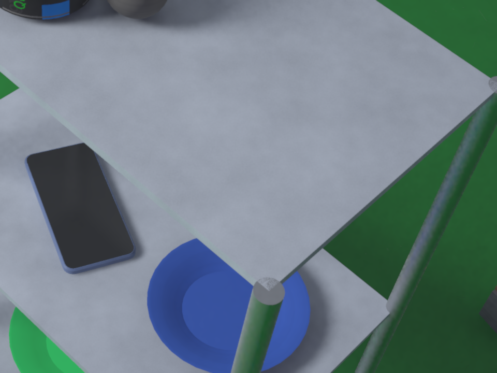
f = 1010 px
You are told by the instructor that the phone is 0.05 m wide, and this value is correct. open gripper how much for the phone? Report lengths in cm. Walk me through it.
Physical size: about 5.0 cm (as stated)
There's nothing to calculate: the width is 5.0 cm.
